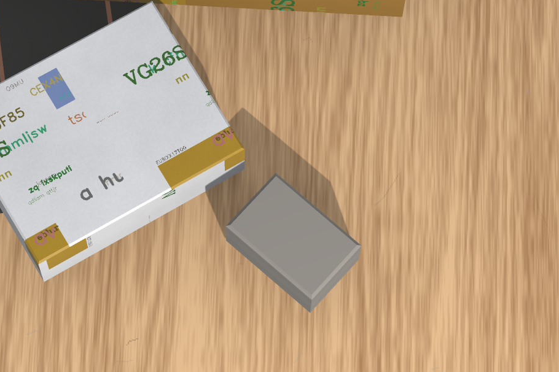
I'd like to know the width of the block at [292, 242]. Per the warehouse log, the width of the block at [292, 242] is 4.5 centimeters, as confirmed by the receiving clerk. It's 4.5 centimeters.
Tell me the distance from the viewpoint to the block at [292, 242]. 85.2 centimeters from the camera.
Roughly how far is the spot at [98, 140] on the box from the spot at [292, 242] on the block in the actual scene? It comes to 8.2 centimeters.
